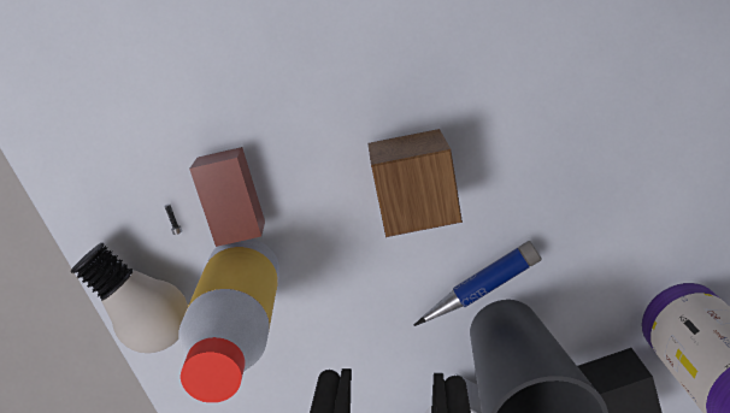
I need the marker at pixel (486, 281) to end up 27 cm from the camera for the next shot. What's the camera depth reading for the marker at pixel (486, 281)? 43.2 cm
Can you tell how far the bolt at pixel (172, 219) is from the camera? 41.9 cm
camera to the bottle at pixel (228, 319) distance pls 34.7 cm
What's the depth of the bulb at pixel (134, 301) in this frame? 40.2 cm
